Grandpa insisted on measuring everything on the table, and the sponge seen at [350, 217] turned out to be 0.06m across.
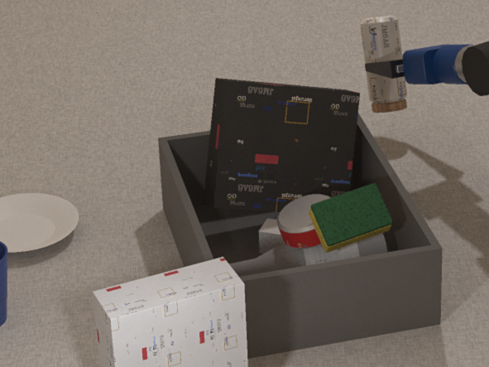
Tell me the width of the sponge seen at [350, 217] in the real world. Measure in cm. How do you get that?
Actual span ~ 6.0 cm, as given
Answer: 6.0 cm
